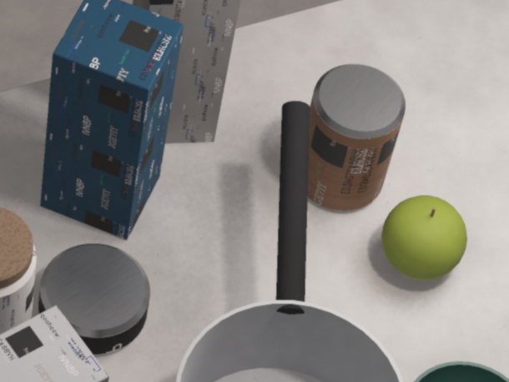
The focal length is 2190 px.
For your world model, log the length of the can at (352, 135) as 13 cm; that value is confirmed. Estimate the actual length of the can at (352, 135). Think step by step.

True size ≈ 13.0 cm, as given
Answer: 13.0 cm
